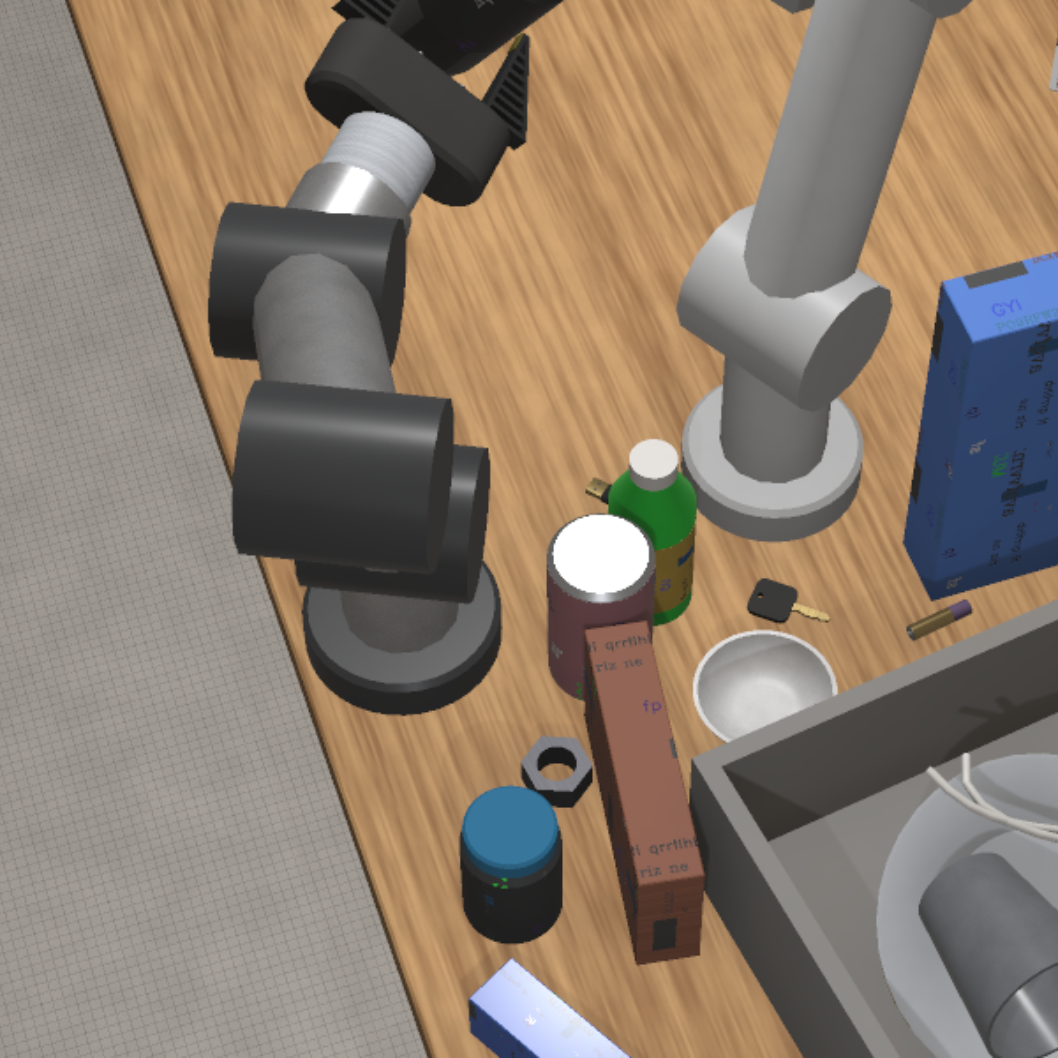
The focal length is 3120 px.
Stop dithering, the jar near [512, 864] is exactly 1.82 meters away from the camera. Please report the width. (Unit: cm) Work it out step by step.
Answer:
Distance from the camera = 182.0 cm (from the question)
Opposite edges: (461, 865), (561, 865)
Apparent size = 561 - 461 = 100 px
Real size = distance from the camera × apparent size / focal length = 182.0 × 100 / 3120 = 5.8 cm
